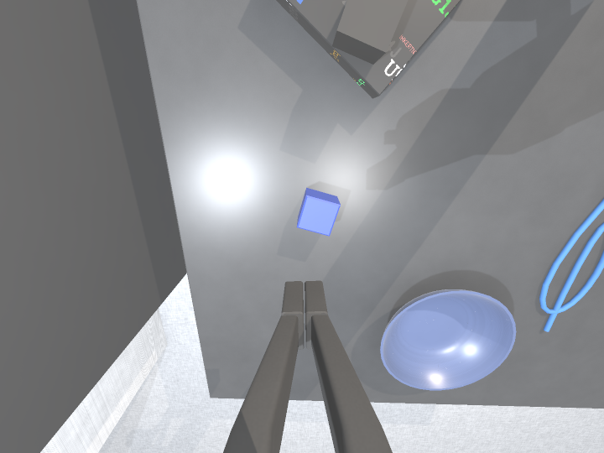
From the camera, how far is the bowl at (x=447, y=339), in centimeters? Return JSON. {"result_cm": 33.2}
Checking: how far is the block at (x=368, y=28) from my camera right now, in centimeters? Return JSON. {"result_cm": 16.4}
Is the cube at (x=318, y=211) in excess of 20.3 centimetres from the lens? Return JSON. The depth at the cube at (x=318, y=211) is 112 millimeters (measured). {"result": false}
